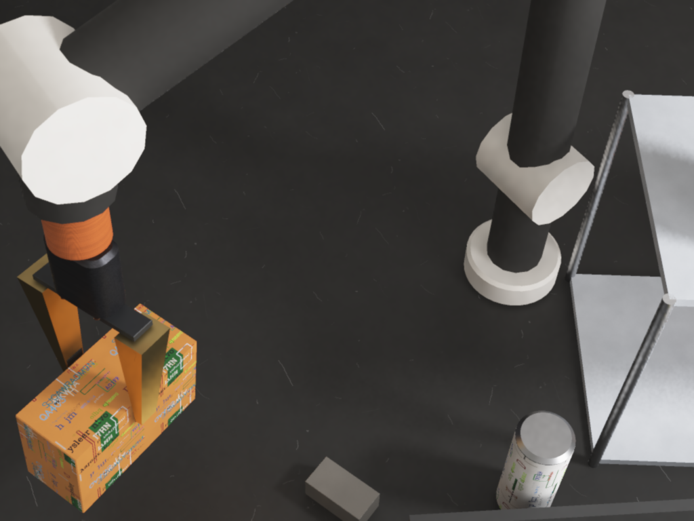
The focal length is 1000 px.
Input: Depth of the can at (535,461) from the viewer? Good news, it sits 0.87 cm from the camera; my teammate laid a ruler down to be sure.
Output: About 0.867 m, going by the photo. Is 0.87 cm a typo?
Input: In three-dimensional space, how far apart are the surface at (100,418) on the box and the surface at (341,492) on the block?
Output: 0.264 m
